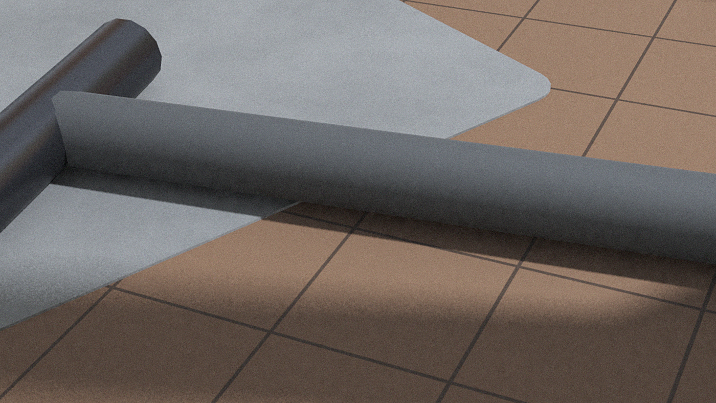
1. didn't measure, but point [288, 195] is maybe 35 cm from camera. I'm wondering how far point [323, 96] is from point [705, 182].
15.3 cm
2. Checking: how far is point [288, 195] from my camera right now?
35.7 cm
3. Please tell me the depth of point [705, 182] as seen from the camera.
31.9 cm
